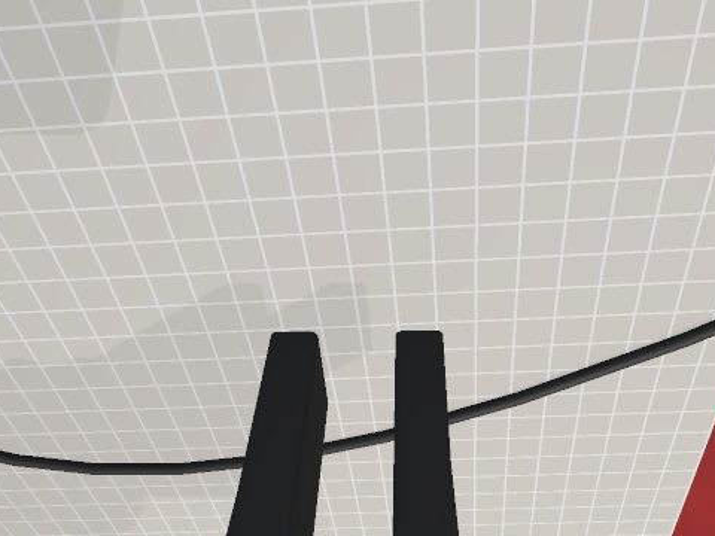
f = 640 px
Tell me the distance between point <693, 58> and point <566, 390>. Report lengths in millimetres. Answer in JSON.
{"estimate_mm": 87}
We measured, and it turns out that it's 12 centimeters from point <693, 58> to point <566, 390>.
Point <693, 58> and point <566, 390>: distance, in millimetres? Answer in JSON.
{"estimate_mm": 120}
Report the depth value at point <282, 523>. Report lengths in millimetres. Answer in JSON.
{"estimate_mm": 123}
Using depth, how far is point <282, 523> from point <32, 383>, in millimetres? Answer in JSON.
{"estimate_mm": 151}
